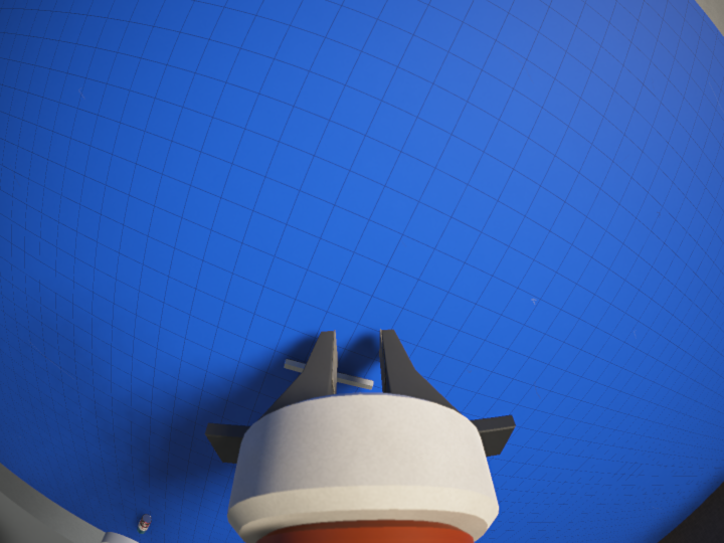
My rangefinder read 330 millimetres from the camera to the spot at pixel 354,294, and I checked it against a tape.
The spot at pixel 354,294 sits 330 millimetres from the camera.
